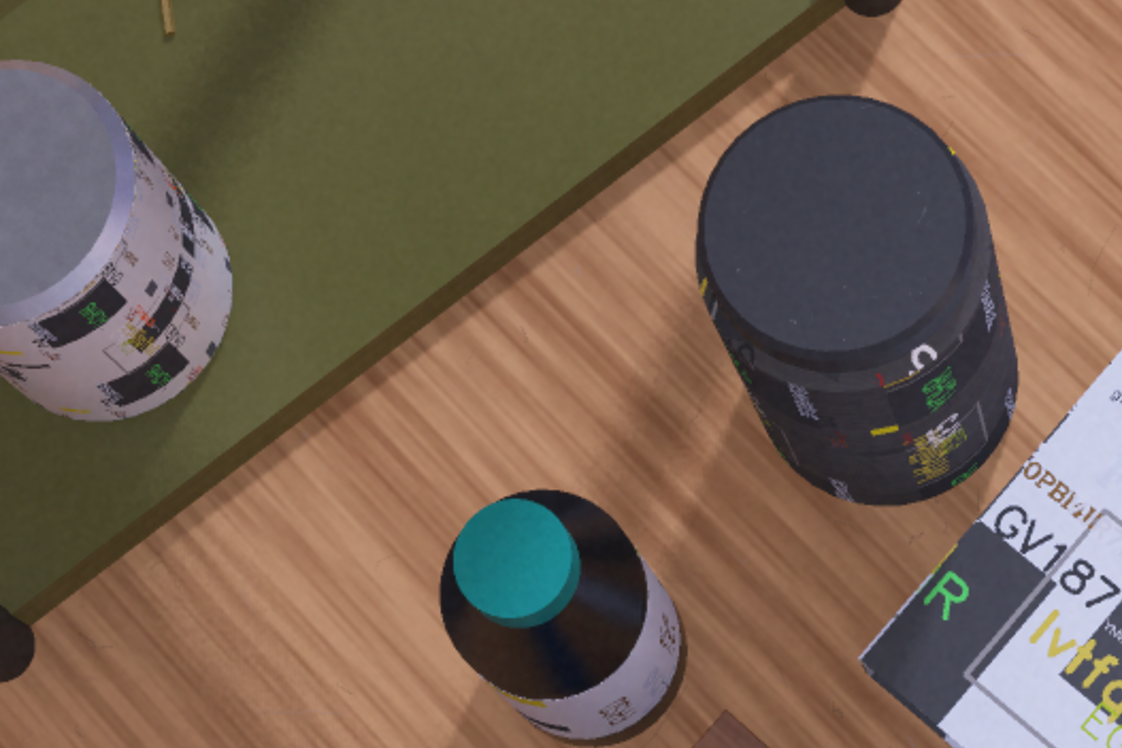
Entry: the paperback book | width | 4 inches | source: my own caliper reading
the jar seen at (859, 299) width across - 3 inches
